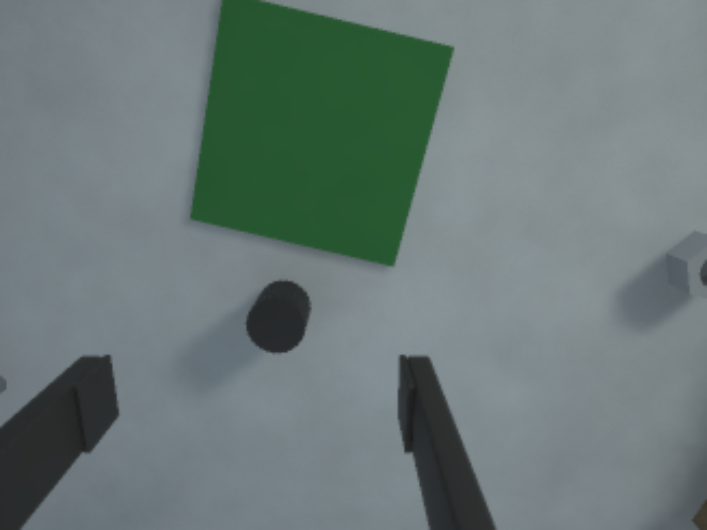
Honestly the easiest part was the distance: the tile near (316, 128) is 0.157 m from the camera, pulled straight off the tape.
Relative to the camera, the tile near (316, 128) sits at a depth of 0.157 m.
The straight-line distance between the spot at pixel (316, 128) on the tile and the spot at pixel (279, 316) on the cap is 0.069 m.
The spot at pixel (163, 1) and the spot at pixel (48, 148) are 0.071 m apart.
